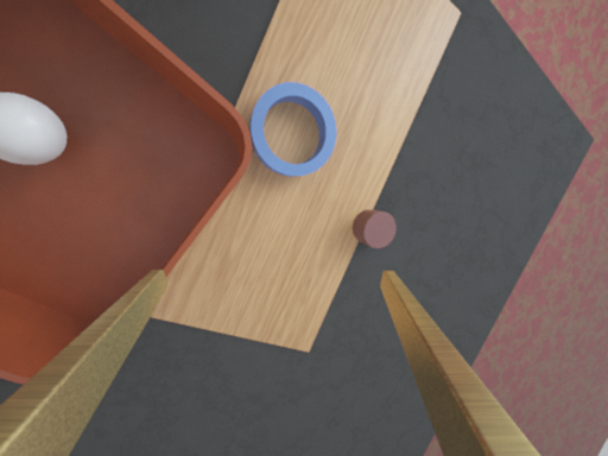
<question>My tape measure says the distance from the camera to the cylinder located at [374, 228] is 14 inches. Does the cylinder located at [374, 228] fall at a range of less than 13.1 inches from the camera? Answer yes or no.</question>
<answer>No</answer>
